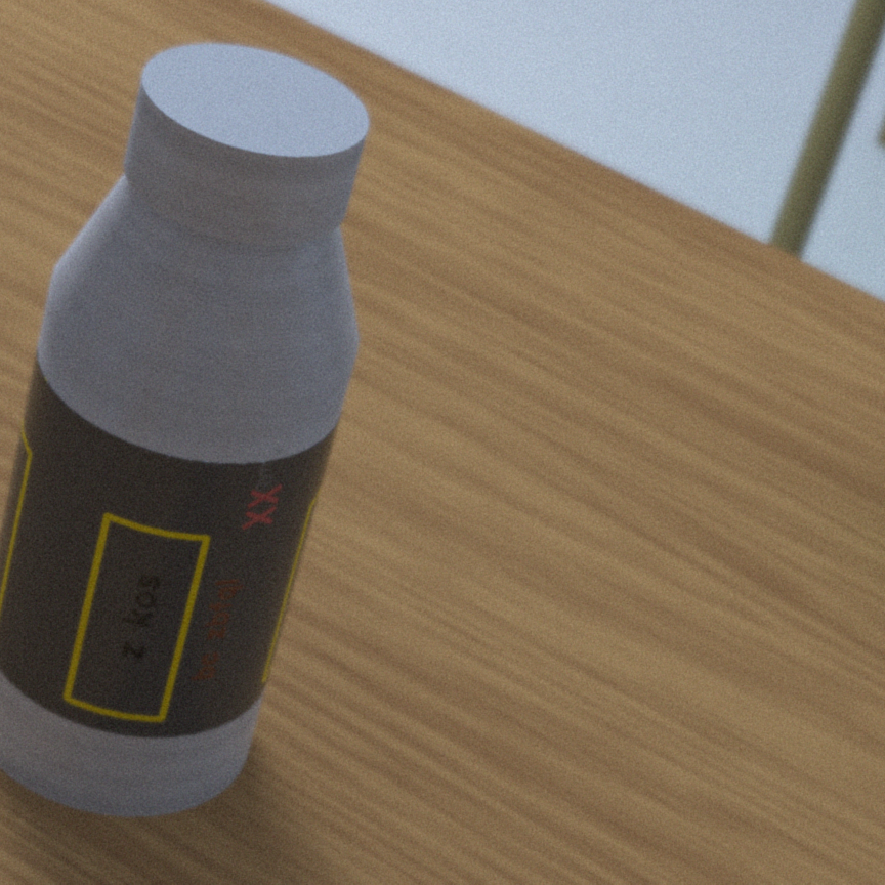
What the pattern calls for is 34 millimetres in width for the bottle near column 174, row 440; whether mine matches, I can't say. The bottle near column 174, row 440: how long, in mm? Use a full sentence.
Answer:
Along its longest axis, the bottle near column 174, row 440 measures 111 millimetres.
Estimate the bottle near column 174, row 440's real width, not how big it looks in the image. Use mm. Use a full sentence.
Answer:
The span of the bottle near column 174, row 440 from edge to edge is 42 millimetres.
